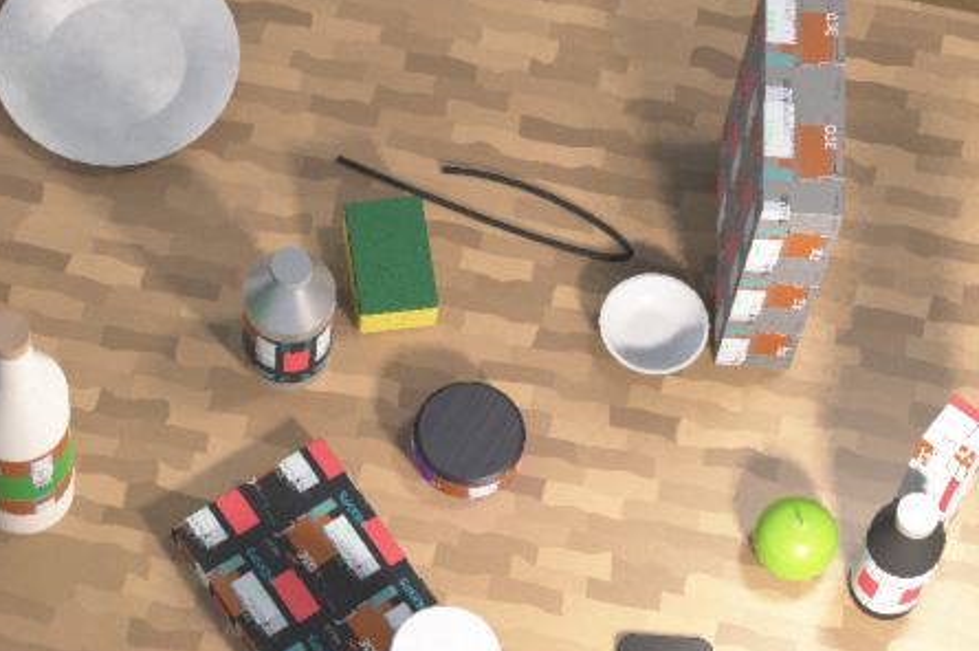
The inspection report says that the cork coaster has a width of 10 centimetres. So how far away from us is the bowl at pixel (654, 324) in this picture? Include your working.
Physical size: about 8.1 cm
Endpoints: (601, 323), (707, 323)
Size in pixels = 707 - 601 = 106 px
Focal length: about 4080 px
Distance = focal length * physical size / size in pixels = 4080 * 8.1 / 106 = 311.8 cm
